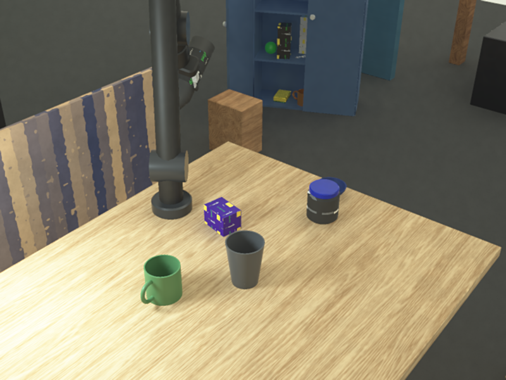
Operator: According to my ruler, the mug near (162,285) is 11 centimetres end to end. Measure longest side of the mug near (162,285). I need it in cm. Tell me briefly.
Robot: According to the information above, 11 centimetres.
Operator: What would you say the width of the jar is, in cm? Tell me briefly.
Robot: 8 centimetres wide.
